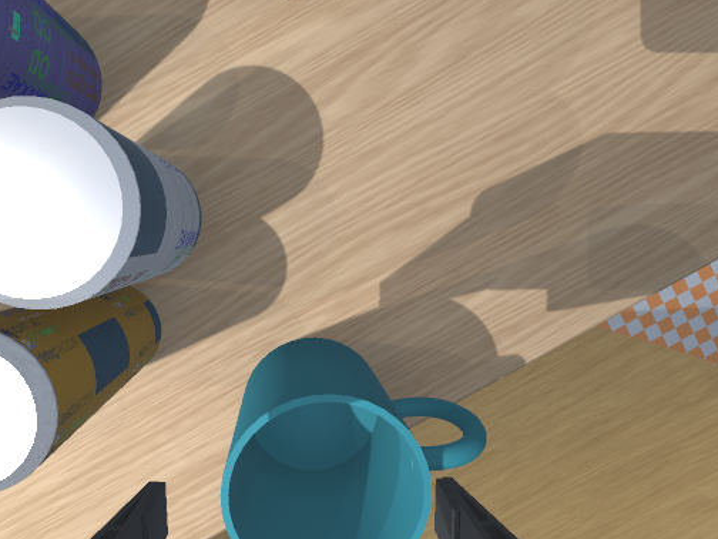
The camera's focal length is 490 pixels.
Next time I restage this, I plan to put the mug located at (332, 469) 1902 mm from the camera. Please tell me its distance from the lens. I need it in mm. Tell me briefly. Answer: Roughly 278 mm.
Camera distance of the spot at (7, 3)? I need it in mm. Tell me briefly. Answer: Close to 160 mm.
